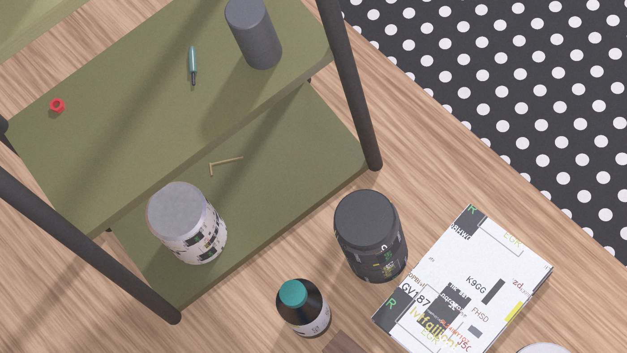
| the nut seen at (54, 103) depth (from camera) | 106 cm |
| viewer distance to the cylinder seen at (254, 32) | 97 cm |
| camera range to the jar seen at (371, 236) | 115 cm |
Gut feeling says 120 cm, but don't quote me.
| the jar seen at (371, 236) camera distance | 115 cm |
